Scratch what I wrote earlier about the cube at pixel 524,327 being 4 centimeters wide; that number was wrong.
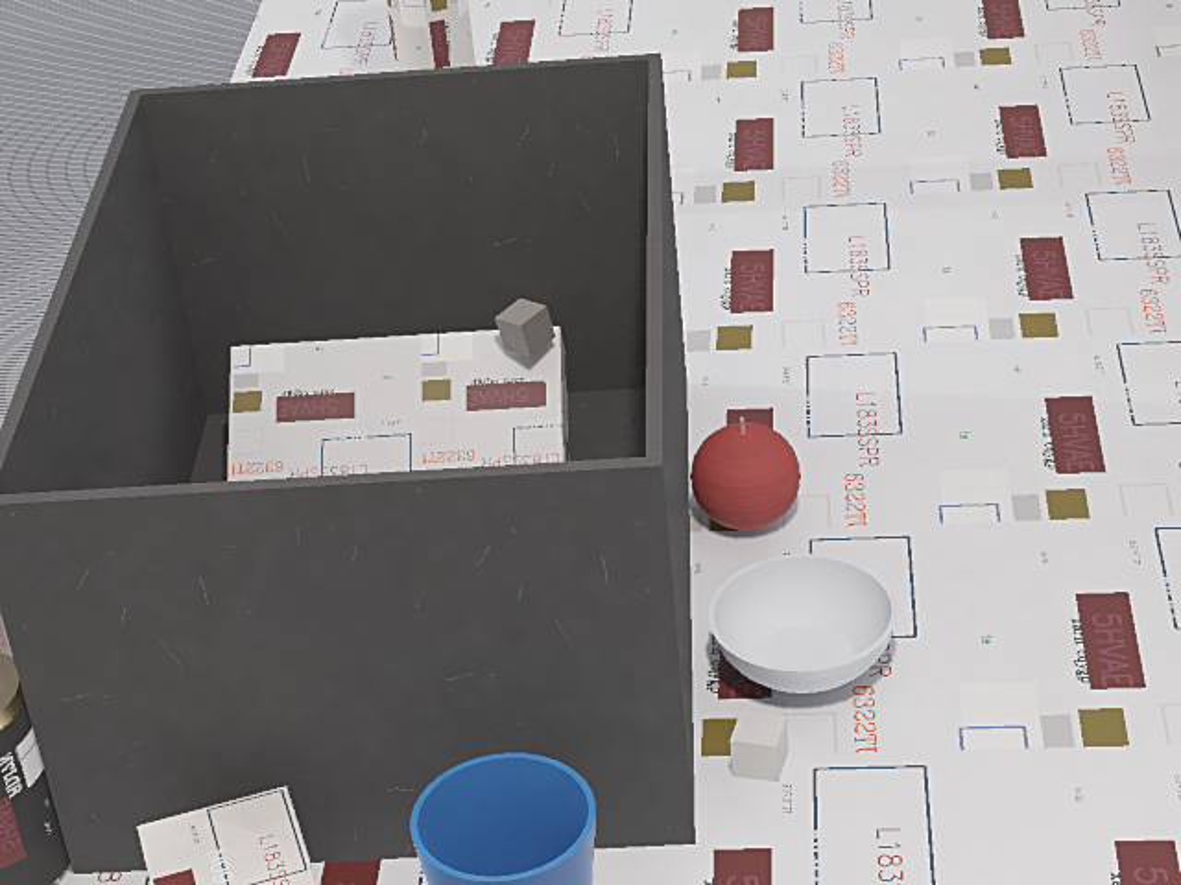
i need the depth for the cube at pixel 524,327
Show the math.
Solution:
Real size ≈ 3.1 cm
Endpoints: (504, 344), (548, 310)
Size in the image = √((548 − 504)² + (344 − 310)²) = 56 px
Focal length ≈ 2510 px
Depth = focal length × real size ÷ size in the image = 2510 × 3.1 ÷ 56 = 138.9 cm
